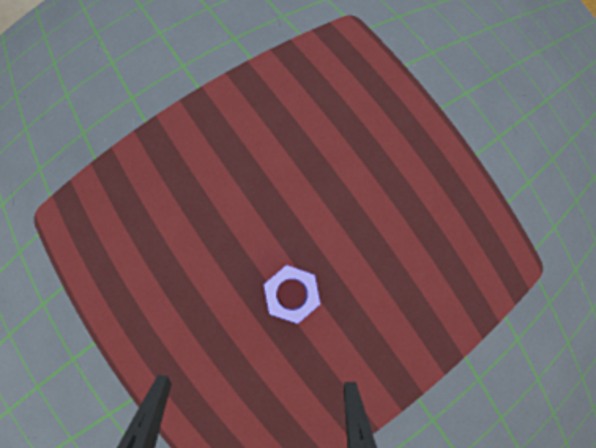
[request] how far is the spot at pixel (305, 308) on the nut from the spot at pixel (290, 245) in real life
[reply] Just about 3.7 cm.
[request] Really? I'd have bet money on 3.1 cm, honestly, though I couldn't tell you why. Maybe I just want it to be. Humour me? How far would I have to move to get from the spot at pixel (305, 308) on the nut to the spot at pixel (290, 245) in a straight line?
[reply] roughly 3.7 cm
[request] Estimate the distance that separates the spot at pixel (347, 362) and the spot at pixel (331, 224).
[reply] I'd say 7.7 cm.
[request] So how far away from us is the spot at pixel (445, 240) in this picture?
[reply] 19.7 cm.
